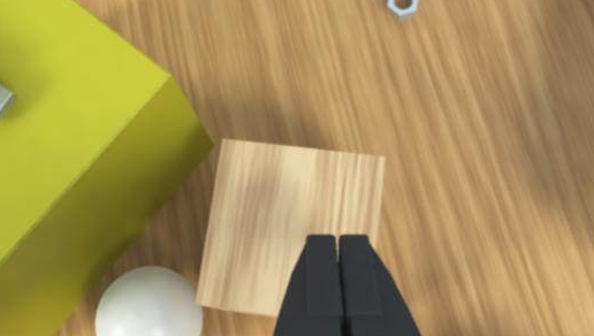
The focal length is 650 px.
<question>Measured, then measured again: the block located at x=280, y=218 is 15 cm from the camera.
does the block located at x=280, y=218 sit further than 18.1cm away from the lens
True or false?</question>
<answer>false</answer>
